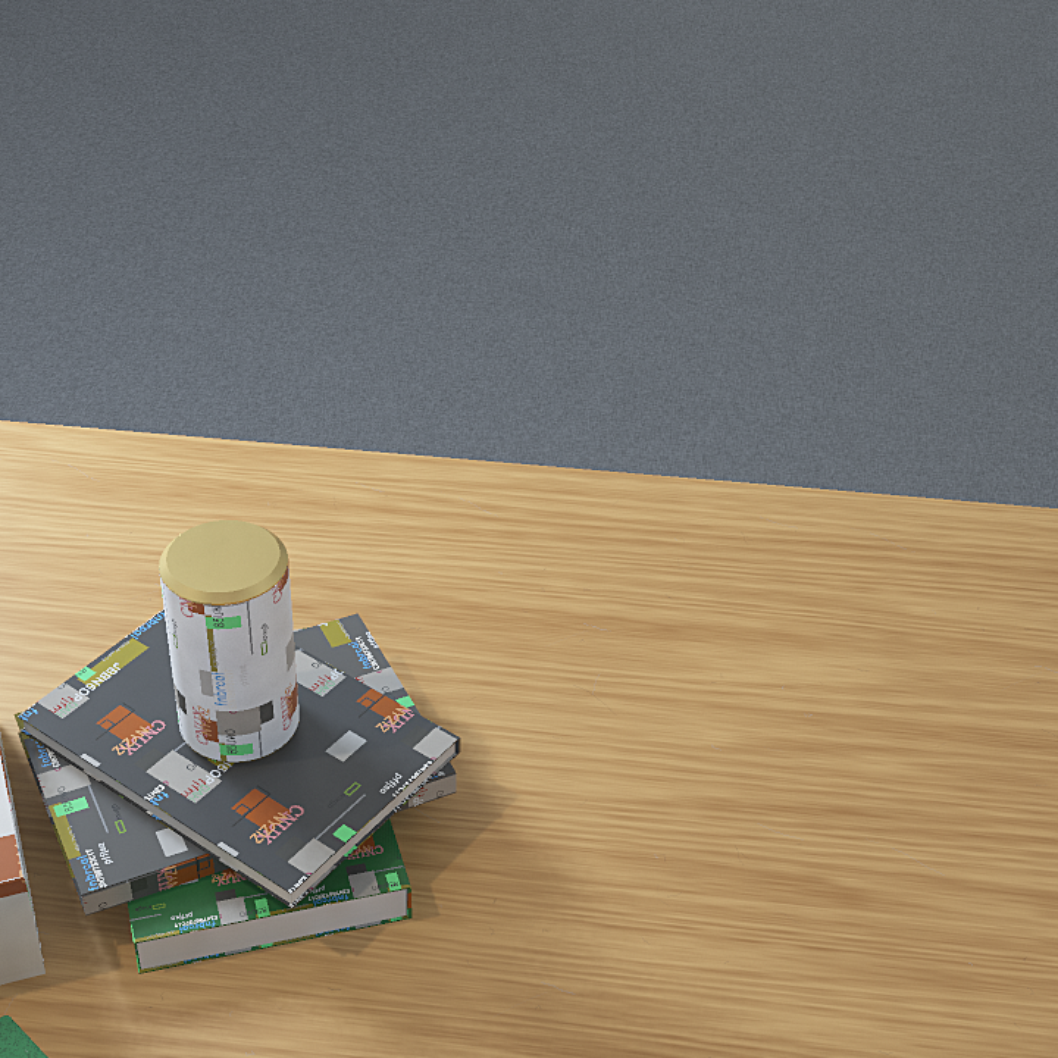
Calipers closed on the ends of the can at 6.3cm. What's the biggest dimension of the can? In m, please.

0.063 meters end to end.

